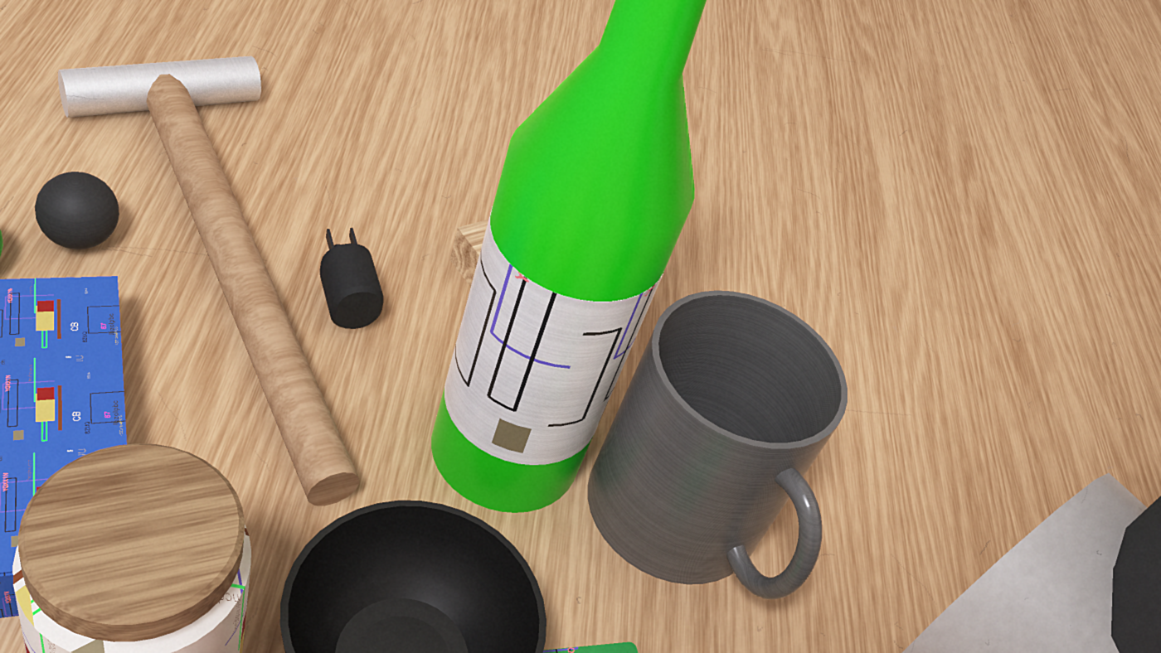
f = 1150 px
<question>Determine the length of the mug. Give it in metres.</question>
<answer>The span of the mug along its longest direction is 0.141 m.</answer>
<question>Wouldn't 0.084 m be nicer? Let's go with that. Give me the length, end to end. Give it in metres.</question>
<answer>The span of the mug along its longest direction is 0.141 m.</answer>
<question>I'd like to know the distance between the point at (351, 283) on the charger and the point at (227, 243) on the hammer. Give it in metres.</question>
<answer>The direct distance between the point at (351, 283) on the charger and the point at (227, 243) on the hammer works out to 0.069 m.</answer>
